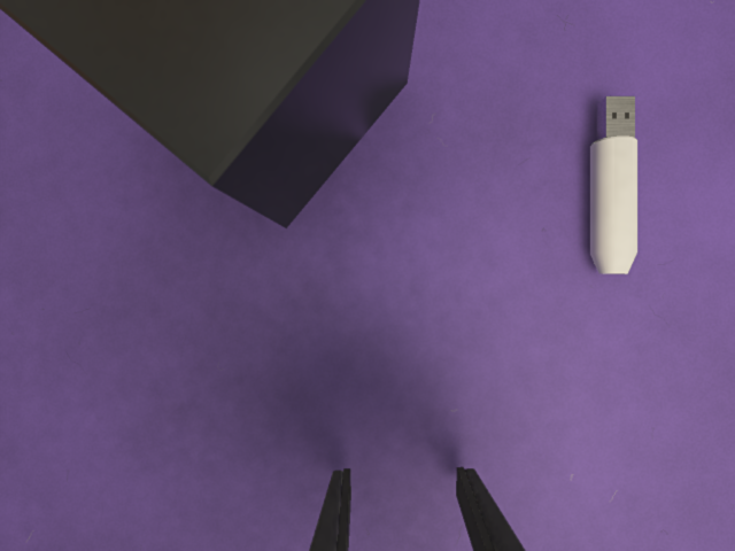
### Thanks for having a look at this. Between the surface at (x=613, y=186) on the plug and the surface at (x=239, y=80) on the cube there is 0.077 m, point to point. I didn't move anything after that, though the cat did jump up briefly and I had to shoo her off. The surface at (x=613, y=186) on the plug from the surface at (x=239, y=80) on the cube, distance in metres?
0.077 m.

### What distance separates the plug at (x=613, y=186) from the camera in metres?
0.086 m.

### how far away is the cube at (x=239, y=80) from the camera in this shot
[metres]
0.051 m.

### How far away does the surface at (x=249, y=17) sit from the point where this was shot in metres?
0.051 m.

